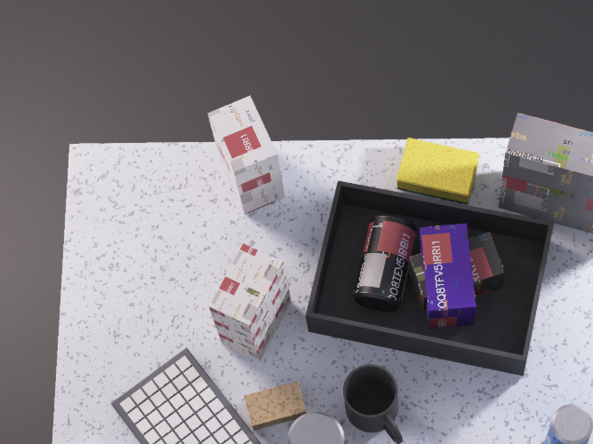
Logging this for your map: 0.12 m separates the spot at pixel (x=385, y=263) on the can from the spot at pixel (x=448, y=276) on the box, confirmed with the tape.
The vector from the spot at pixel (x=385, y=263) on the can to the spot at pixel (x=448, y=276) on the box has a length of 0.12 m.
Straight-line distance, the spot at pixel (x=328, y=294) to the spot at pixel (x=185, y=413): 0.35 m.
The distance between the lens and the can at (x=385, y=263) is 3.33 m.
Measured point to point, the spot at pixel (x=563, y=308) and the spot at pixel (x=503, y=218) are 0.2 m apart.
